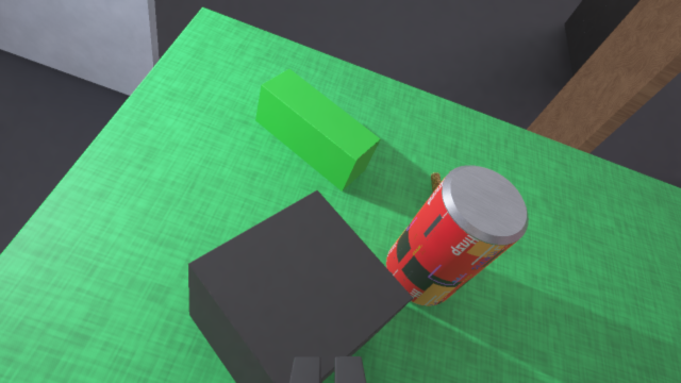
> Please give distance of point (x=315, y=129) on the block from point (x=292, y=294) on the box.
It comes to 182 millimeters.
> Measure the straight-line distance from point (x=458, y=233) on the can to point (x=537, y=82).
I get 2219 millimeters.
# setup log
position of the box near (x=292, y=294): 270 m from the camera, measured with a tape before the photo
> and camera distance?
It looks closer to 266 millimeters, so I'd double-check that 270 m.
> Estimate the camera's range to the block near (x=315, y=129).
Its depth is about 405 millimeters.
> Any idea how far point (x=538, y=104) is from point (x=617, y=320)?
Looks like 1904 millimeters.
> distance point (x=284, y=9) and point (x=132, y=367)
That's roughly 1973 millimeters.
